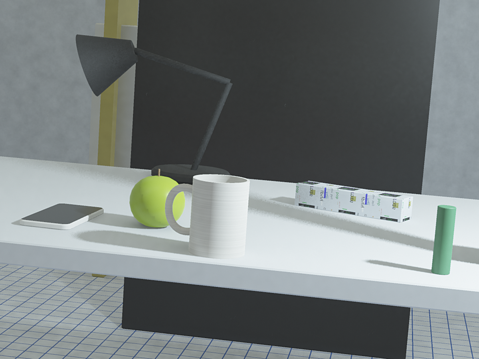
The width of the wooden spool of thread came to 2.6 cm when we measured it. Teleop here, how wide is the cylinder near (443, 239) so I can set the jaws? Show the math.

Depth ≈ 127.6 cm
Edges: (434, 239), (452, 240)
Span in the image = √((452 - 434)² + (240 - 239)²) = 18 px
Focal length ≈ 1040 px
Actual span = depth × span in the image / focal length = 127.6 × 18 / 1040 = 2.2 cm
